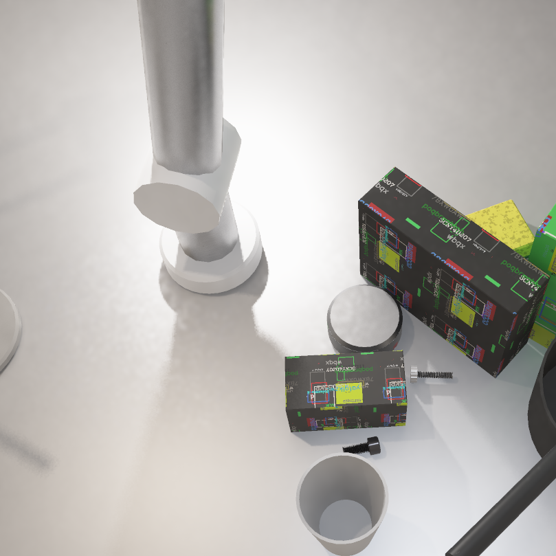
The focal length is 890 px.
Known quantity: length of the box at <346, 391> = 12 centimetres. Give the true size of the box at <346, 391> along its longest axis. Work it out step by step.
Real size = 12.0 cm (given)
There's nothing to calculate: the length is 12.0 cm.
